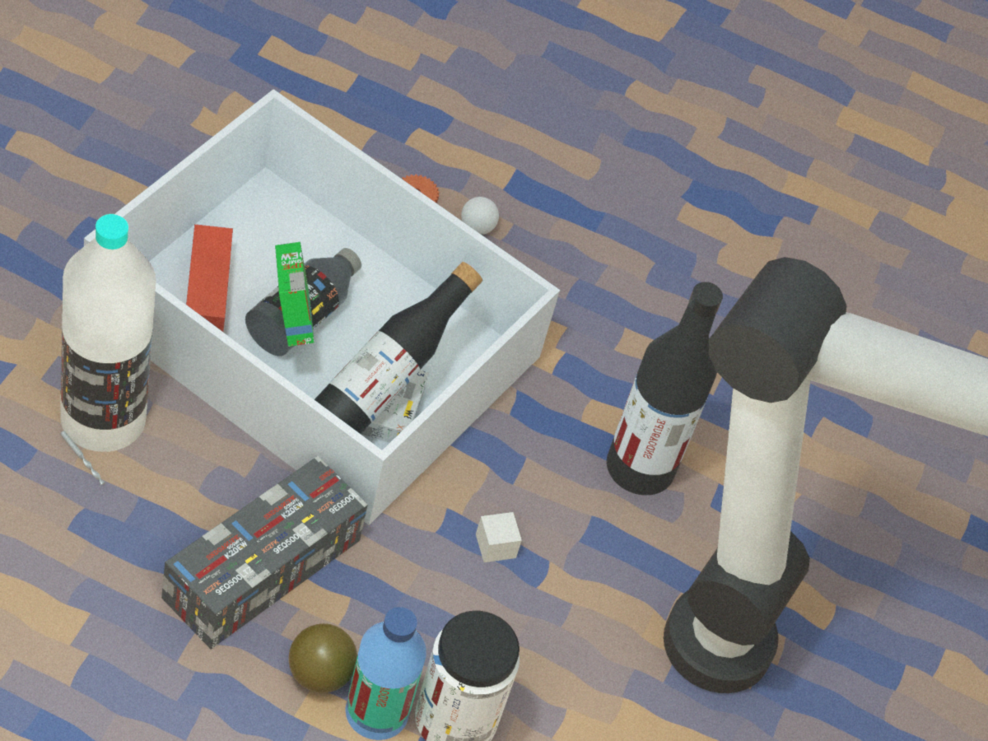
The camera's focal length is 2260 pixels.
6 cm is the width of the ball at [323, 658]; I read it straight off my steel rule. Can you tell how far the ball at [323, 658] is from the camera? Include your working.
True size ~ 6.0 cm, as given
Edge pixels: (290, 650), (354, 665)
Size in the image = sqrt((354 - 290)**2 + (665 - 650)**2) = 66 px
Distance from the camera = focal length * true size / size in the image = 2260 * 6.0 / 66 = 205.5 cm
